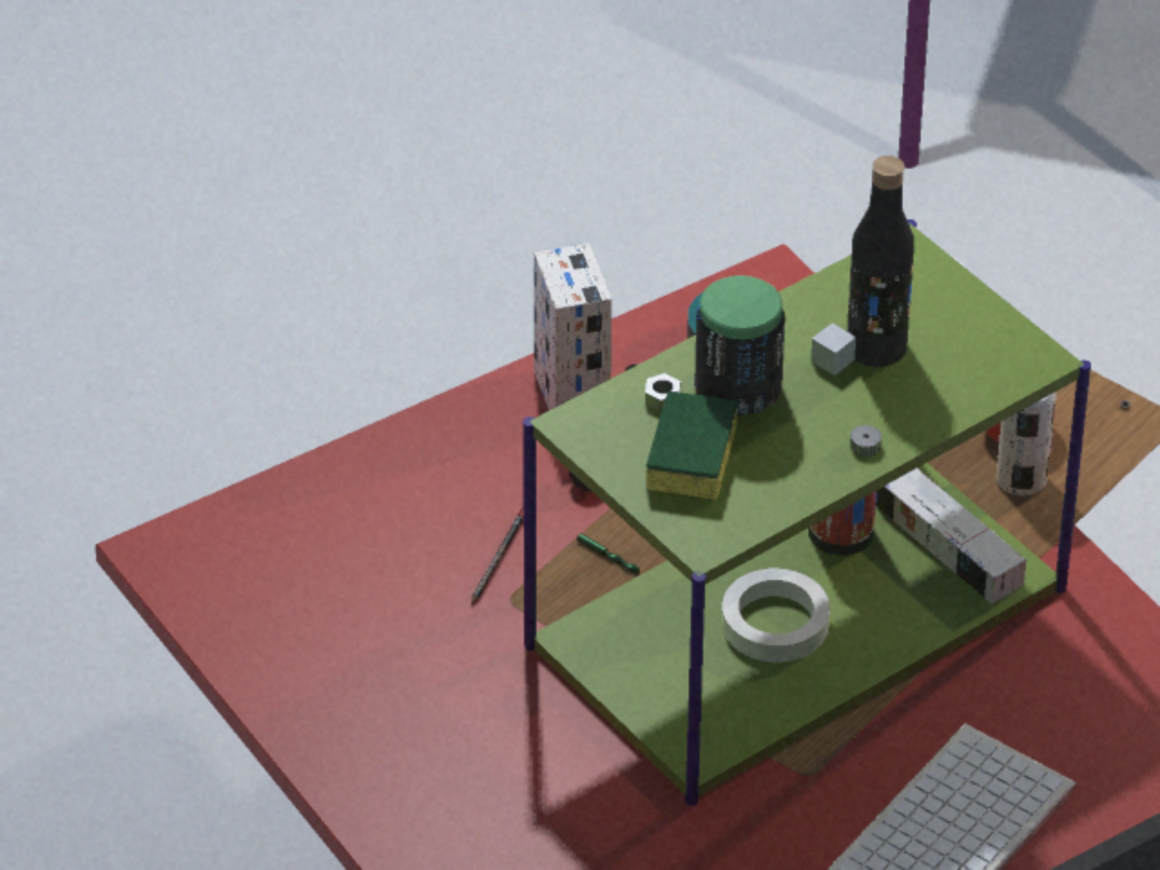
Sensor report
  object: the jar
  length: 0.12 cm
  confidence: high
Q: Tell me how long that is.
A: I think there's been a mix-up: it looks like 0.12 m, not 0.12 cm.
